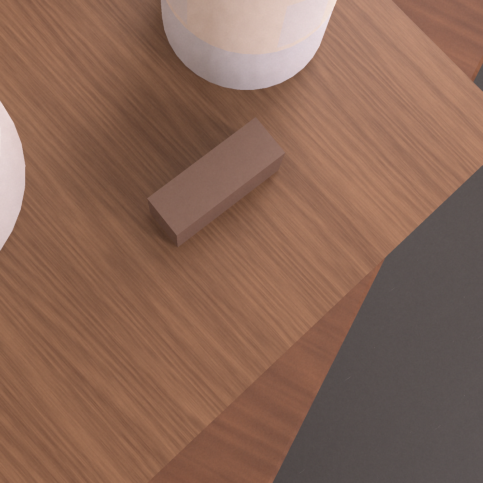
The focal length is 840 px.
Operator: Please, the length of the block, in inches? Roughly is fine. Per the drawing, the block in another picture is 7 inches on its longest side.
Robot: Roughly 2 inches.
